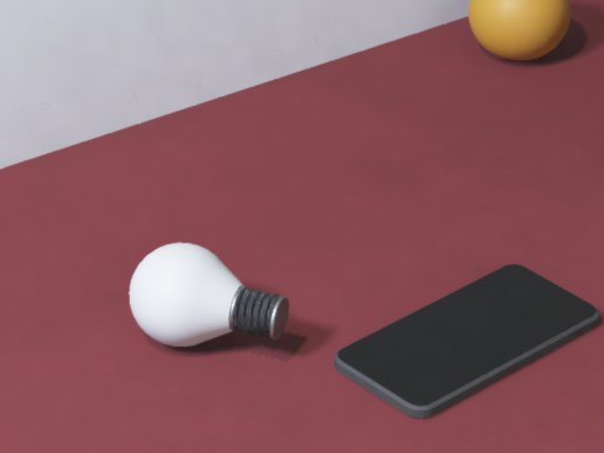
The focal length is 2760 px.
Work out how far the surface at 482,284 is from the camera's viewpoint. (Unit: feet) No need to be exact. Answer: 5
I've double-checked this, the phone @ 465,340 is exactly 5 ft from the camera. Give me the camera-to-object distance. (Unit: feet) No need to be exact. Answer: 5
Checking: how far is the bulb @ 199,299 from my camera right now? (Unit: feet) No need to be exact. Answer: 5
